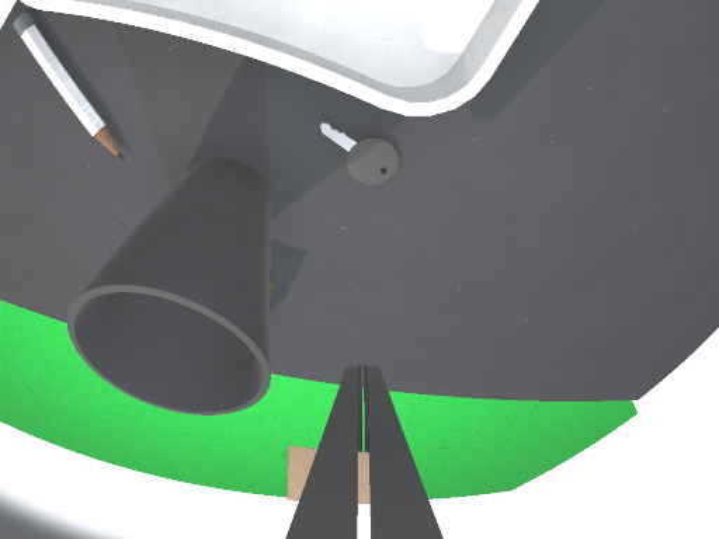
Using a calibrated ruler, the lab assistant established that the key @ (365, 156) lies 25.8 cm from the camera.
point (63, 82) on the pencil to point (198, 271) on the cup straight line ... 20.3 cm
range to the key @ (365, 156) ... 25.8 cm
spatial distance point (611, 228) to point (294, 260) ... 32.8 cm
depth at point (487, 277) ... 35.6 cm
